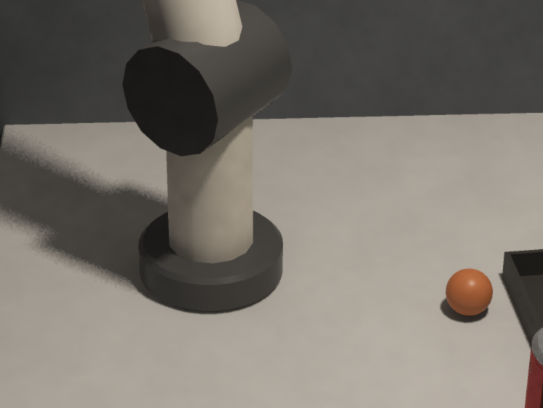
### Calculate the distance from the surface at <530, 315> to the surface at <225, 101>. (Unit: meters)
0.31 m

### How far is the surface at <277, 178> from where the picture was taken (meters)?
1.64 m

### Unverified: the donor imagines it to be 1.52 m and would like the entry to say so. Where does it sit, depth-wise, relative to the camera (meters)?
1.64 m

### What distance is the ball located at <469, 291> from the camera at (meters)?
1.43 m

